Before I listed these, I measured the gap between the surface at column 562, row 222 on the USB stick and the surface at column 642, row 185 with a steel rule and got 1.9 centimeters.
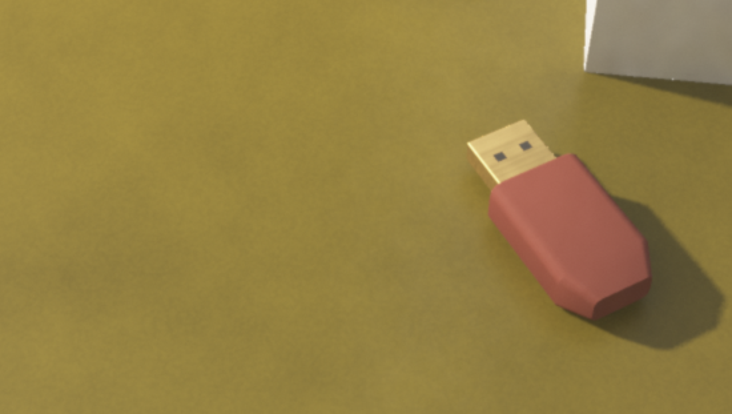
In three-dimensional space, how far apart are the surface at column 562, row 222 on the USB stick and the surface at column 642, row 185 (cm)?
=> 1.9
